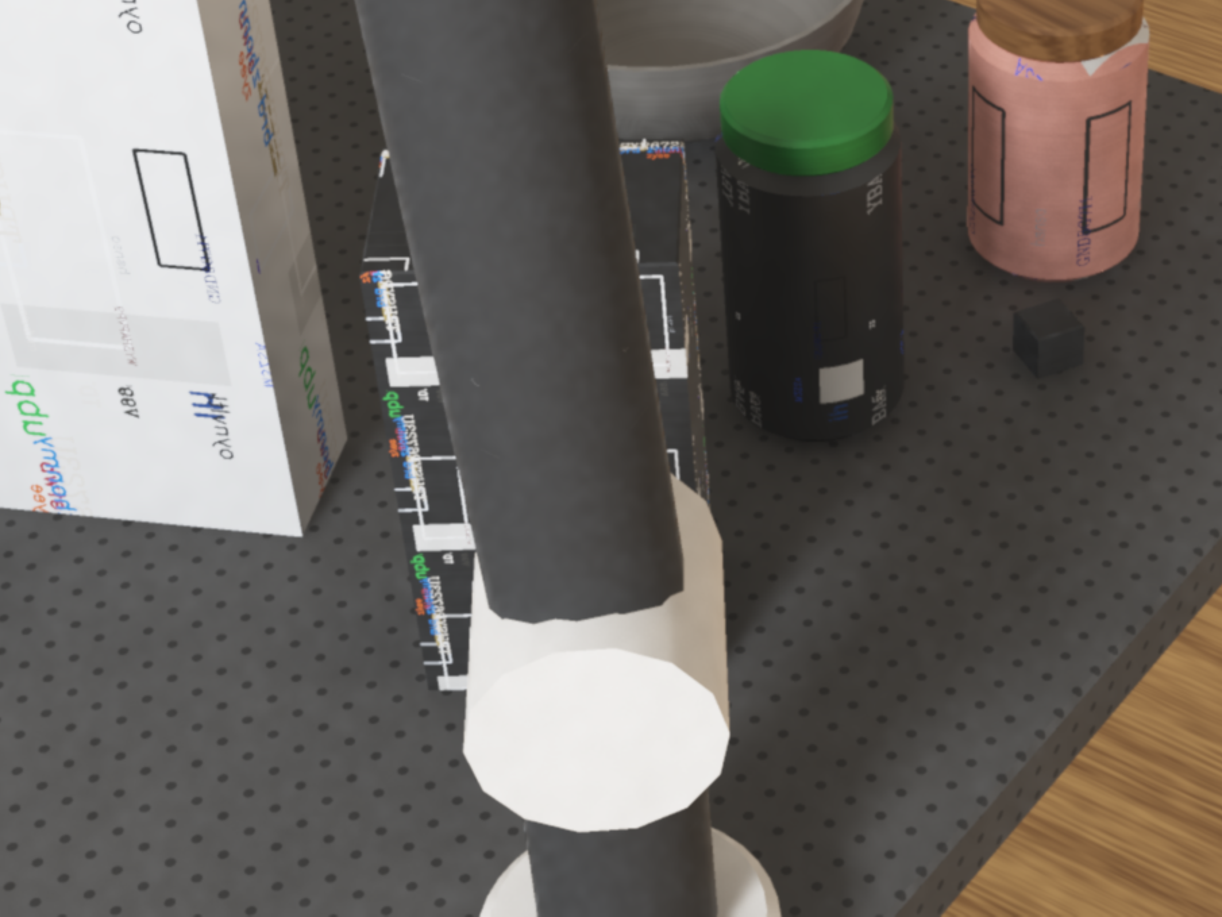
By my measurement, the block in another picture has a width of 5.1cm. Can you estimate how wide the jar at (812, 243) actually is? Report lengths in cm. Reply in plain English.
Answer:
Somewhere near 6.4cm.
